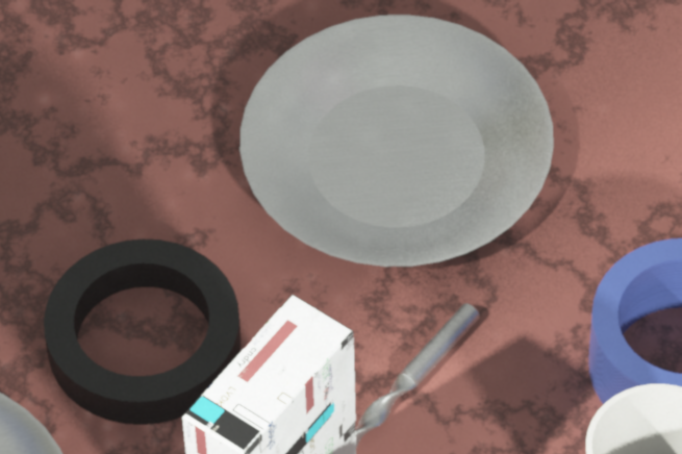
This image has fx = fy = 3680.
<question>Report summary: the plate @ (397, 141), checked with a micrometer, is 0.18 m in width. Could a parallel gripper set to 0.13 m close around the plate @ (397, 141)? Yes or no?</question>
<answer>No</answer>
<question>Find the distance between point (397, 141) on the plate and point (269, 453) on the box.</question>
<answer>It comes to 0.34 m.</answer>
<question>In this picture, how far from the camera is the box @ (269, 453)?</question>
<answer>The camera is 1.87 m from the box @ (269, 453).</answer>
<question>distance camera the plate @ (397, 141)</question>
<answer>It's 2.15 m away.</answer>
